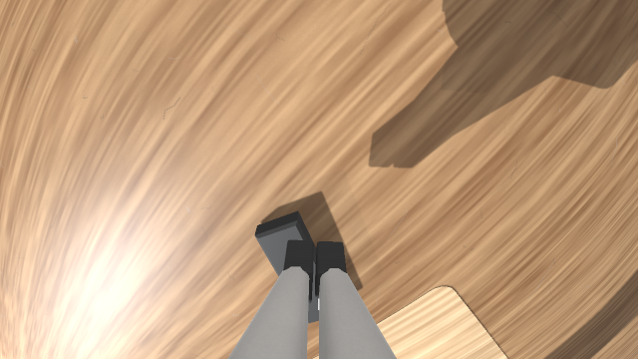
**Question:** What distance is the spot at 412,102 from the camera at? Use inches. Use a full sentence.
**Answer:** The spot at 412,102 has a depth from the camera of 5.4 inches.

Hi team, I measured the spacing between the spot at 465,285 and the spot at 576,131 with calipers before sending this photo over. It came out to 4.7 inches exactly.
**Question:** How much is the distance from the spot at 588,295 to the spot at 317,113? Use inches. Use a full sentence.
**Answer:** The segment joining the spot at 588,295 and the spot at 317,113 has a length of 11.1 inches.

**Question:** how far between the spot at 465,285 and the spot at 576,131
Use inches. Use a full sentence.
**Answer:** The straight-line distance between the spot at 465,285 and the spot at 576,131 is 4.7 inches.

